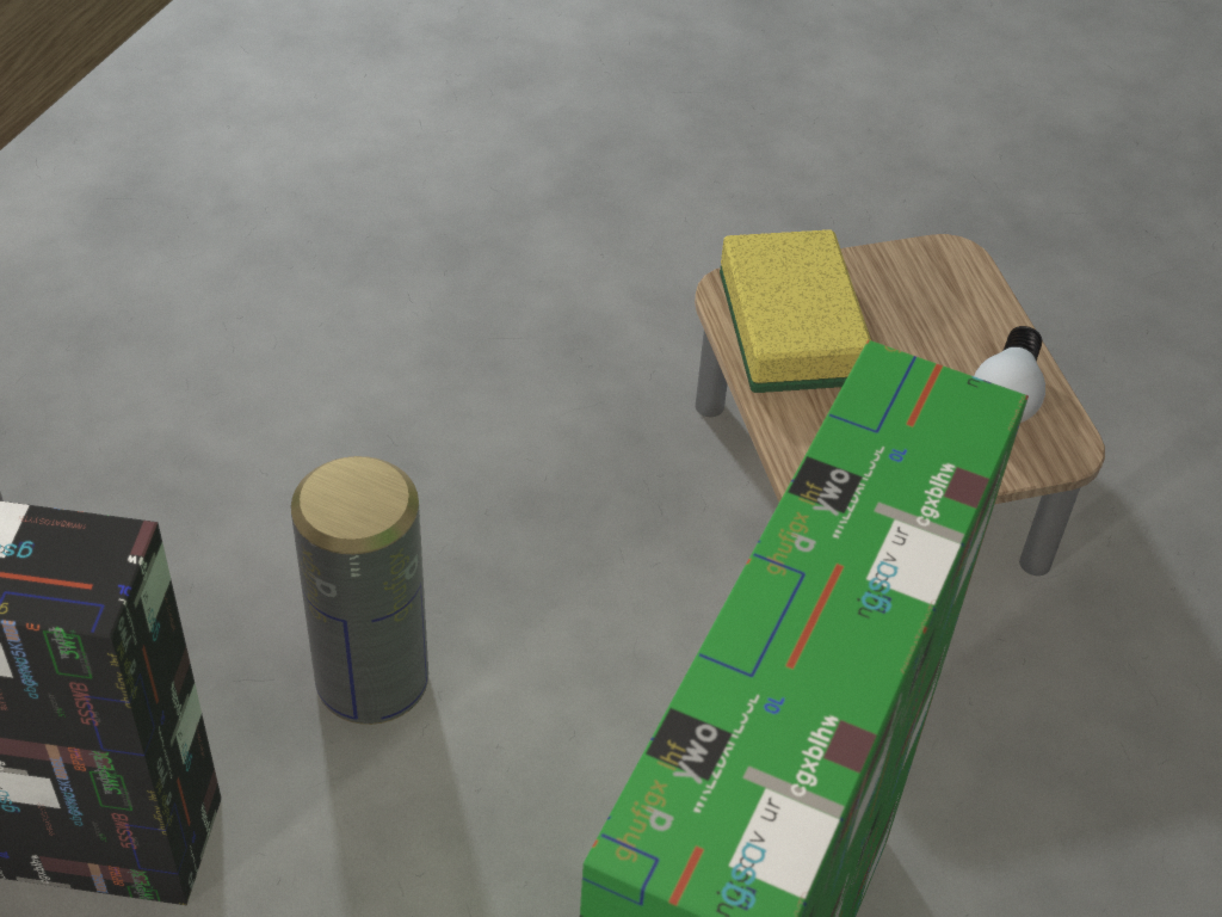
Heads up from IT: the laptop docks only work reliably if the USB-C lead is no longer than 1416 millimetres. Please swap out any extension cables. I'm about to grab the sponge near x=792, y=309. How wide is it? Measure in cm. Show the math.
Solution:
Depth ≈ 85.8 cm
Opposite edges: (734, 324), (855, 292)
Size in pixels = √((855 - 734)² + (324 - 292)²) = 125 px
Focal length ≈ 1760 px
True size = depth · size in pixels / focal length = 85.8 · 125 / 1760 = 6.1 cm
